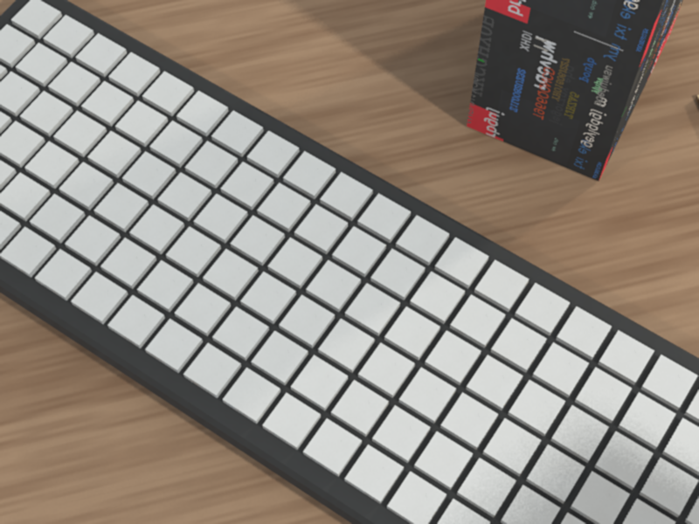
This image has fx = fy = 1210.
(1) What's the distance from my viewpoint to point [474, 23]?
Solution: about 0.577 m
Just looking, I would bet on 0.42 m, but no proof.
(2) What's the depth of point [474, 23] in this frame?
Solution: about 0.577 m
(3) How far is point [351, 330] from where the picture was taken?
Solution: about 0.483 m
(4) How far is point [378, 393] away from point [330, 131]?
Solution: about 0.136 m
